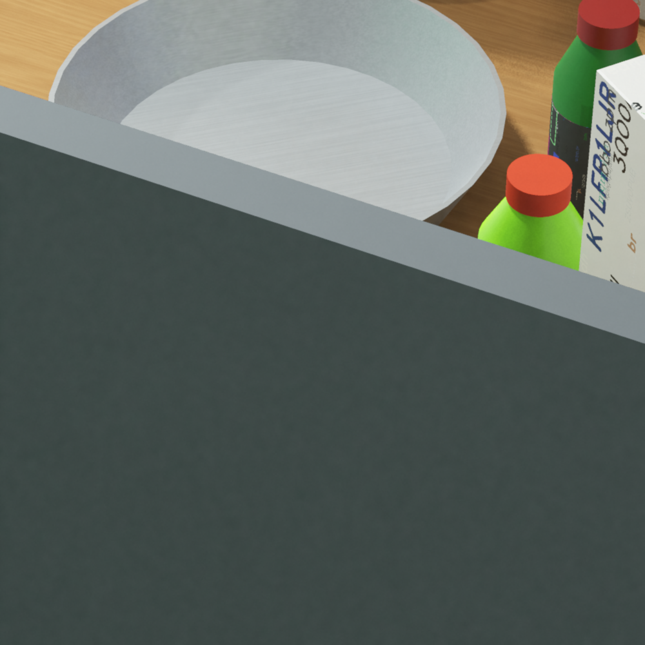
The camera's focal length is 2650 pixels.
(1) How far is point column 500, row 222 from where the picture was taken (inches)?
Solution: Depth: 48.2 in.
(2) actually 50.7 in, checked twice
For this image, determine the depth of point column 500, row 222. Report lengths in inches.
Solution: It's 50.7 in away.
